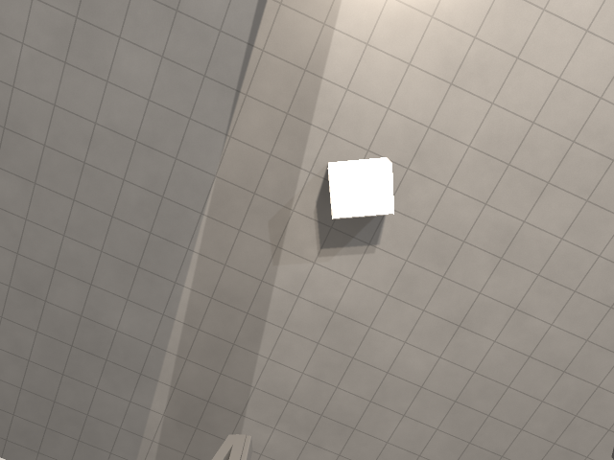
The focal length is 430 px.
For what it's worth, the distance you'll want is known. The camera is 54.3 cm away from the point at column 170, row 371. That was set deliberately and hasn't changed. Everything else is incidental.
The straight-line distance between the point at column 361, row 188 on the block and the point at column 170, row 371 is 33.9 cm.
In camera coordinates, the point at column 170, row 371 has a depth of 54.3 cm.
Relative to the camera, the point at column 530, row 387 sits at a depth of 51.8 cm.
